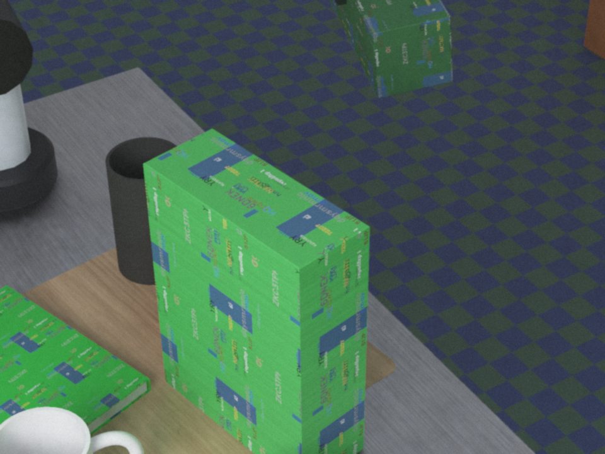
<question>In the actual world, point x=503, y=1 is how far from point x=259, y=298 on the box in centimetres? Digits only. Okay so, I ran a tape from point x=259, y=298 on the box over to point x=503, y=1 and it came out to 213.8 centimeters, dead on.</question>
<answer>213.8</answer>
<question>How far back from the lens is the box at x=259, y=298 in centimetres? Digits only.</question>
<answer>73.6</answer>
